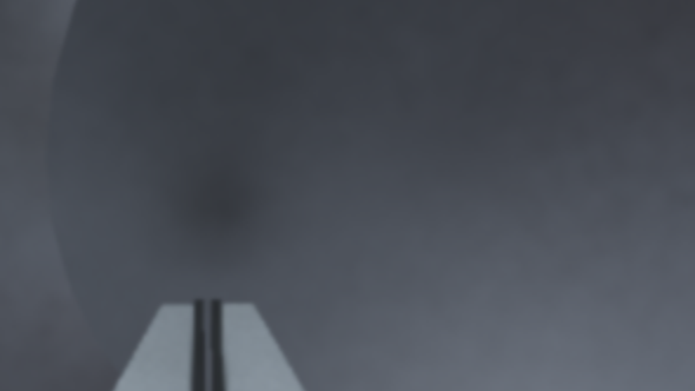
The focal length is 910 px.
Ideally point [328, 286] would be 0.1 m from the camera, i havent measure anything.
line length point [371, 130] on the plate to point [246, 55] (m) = 0.02
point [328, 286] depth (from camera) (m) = 0.13
